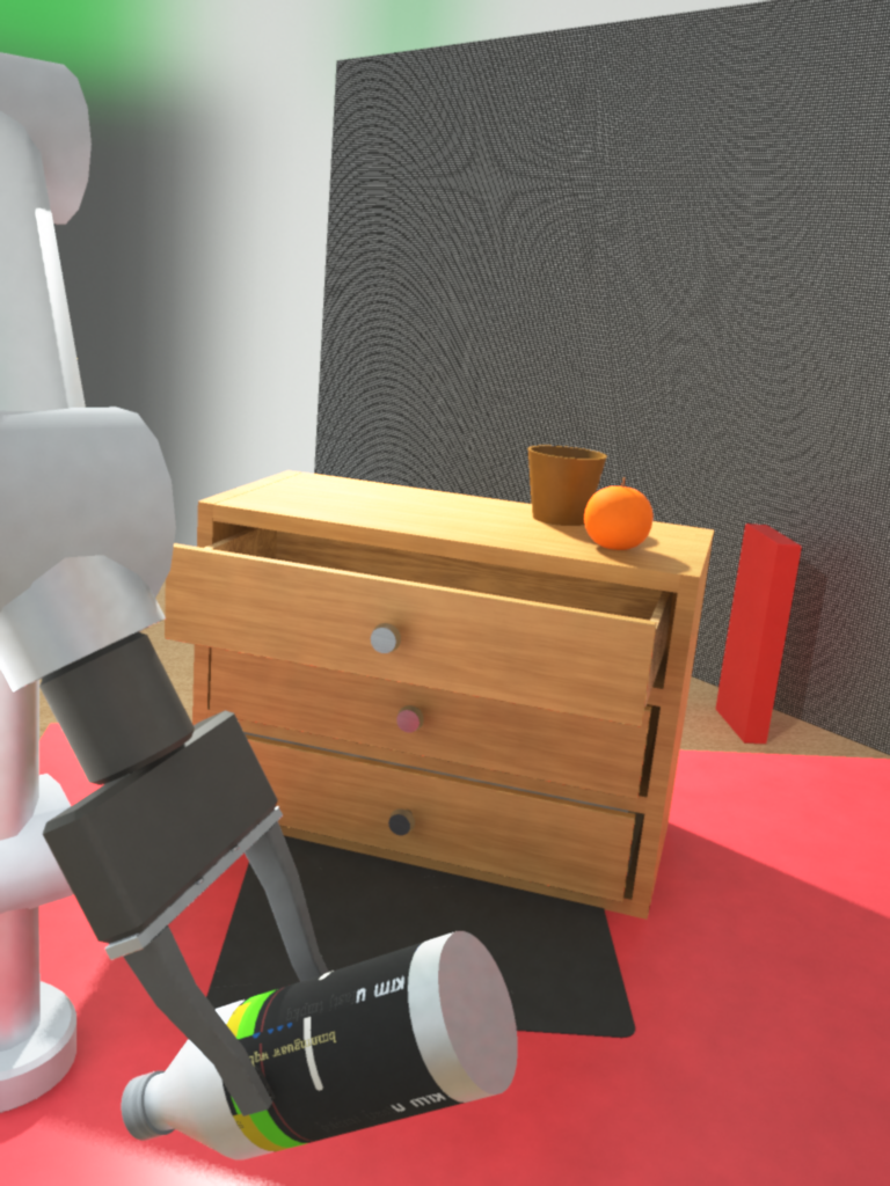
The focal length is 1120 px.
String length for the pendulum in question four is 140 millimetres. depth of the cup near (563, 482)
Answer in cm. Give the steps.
True size ≈ 7.1 cm
Edges: (531, 485), (597, 485)
Size in pixels = 597 - 531 = 66 px
Distance from the camera = focal length * true size / size in pixels = 1120 * 7.1 / 66 = 120.5 cm
